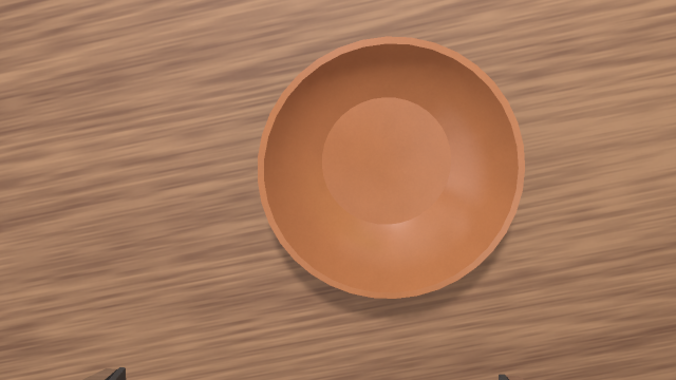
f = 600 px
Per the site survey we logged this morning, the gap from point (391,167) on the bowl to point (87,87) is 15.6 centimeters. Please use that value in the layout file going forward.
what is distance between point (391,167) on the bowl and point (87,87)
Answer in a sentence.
You said it's 15.6 centimeters.
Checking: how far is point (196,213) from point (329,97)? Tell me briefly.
Straight line: 9.3 centimeters.
